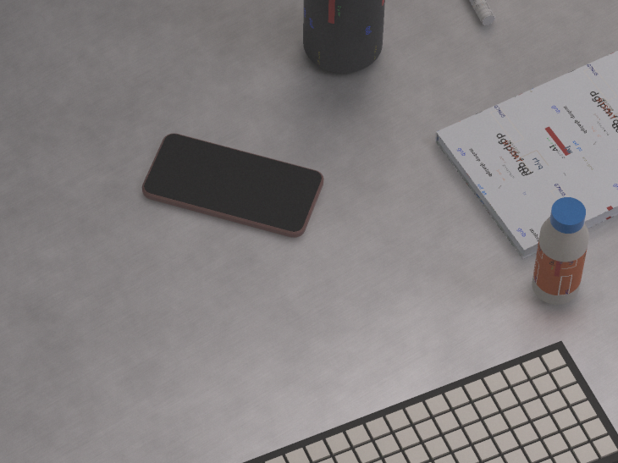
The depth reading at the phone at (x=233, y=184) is 2.14 meters.
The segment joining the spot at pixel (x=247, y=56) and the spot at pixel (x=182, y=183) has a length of 0.17 meters.
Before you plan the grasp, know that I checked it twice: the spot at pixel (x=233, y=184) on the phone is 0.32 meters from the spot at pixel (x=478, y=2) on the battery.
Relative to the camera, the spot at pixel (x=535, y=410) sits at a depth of 1.97 meters.
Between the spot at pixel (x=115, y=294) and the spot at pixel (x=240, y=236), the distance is 0.13 meters.
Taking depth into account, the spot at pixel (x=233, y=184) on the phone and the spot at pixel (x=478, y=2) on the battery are 0.32 meters apart.
